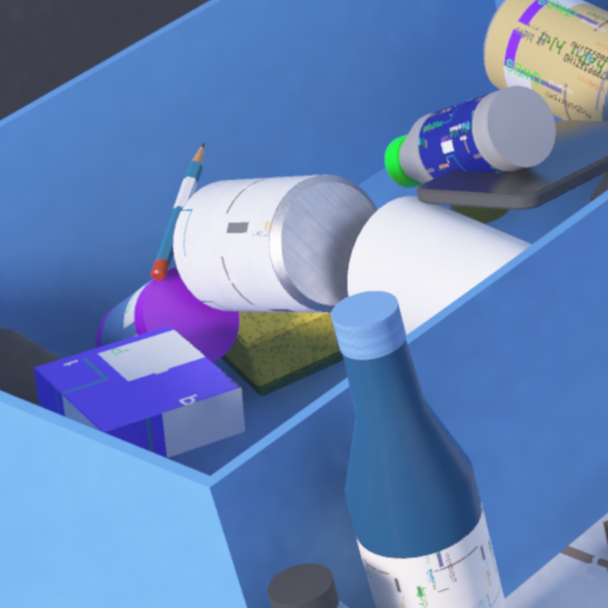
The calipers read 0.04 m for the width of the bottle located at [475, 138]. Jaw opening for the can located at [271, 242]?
0.07 m
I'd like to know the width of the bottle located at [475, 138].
0.04 m
